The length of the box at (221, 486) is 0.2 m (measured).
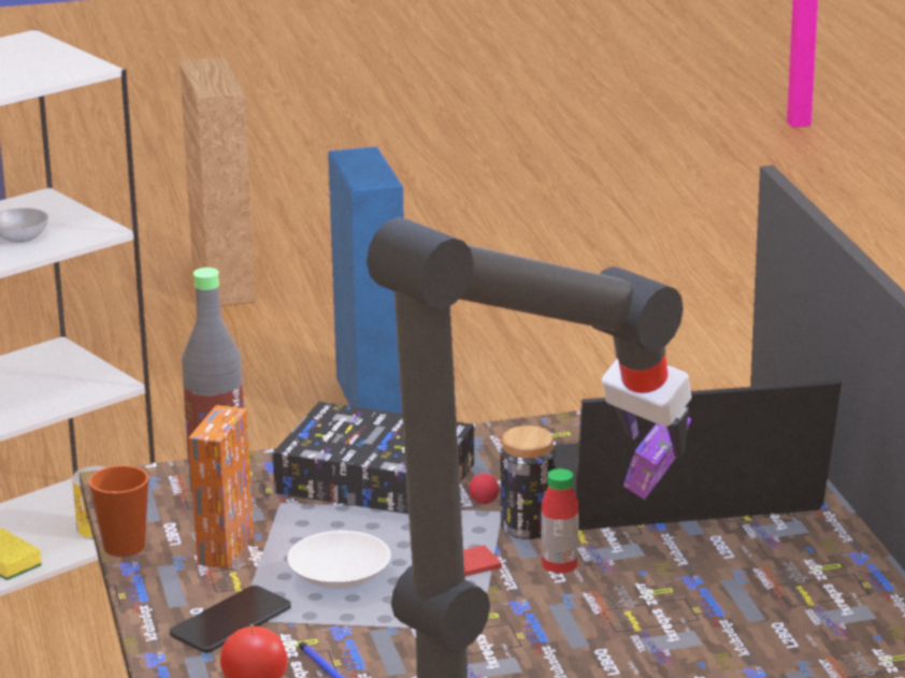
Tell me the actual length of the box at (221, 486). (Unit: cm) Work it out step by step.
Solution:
Actual size ≈ 20.0 cm (your figure)
So the length is 20.0 cm.
